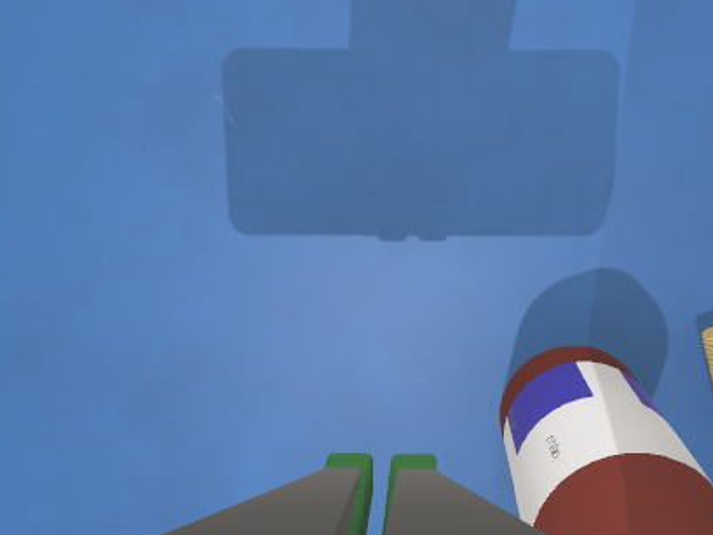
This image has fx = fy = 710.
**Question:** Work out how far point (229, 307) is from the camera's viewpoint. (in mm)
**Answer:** 243 mm.

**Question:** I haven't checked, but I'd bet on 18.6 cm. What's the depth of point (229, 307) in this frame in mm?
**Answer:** 243 mm.

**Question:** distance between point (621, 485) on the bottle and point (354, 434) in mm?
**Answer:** 113 mm.

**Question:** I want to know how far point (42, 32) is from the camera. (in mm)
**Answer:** 227 mm.

